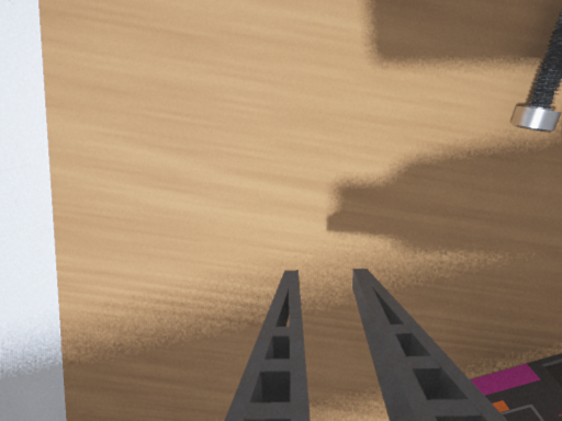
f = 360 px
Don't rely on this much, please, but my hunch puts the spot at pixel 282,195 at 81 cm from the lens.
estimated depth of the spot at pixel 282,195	13.3 cm.
